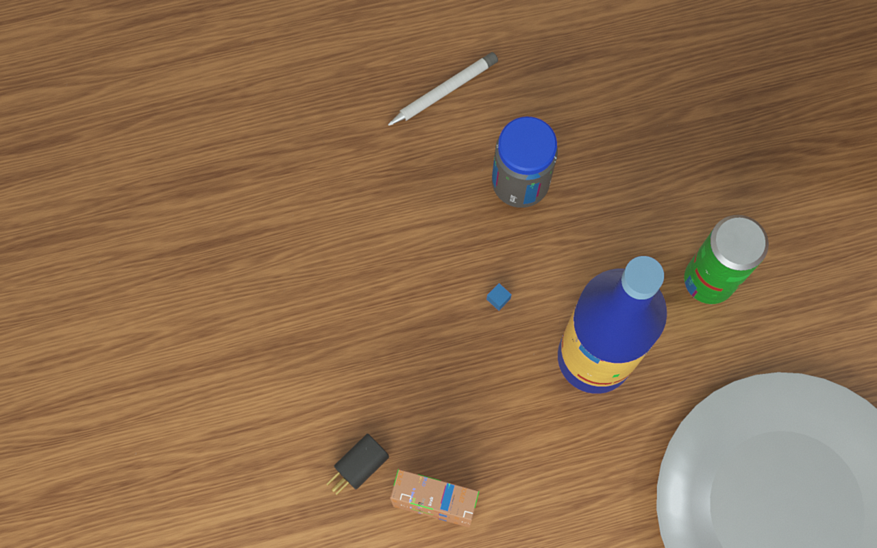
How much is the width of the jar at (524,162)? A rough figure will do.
6 cm
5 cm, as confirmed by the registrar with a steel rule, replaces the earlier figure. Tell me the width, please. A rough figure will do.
5 cm
